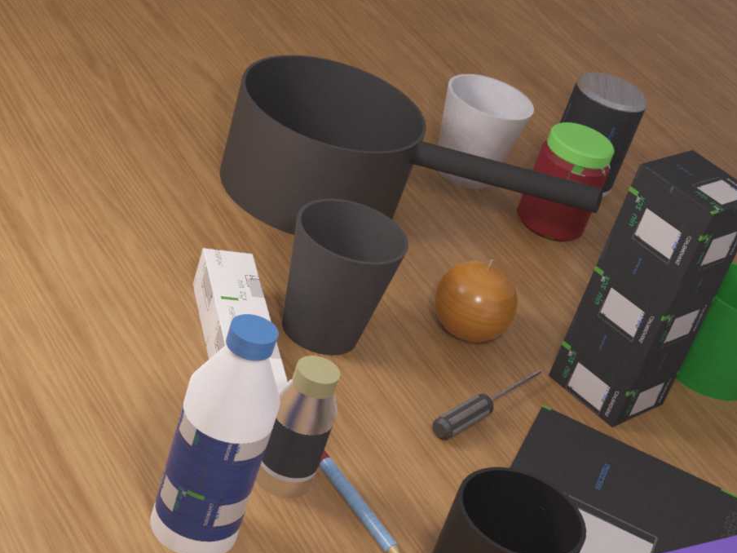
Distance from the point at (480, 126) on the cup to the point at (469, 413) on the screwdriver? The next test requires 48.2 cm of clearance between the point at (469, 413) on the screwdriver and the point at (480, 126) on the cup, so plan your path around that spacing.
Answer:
38.7 cm
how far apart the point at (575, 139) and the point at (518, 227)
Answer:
10.2 cm
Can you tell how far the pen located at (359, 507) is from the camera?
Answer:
111.2 cm
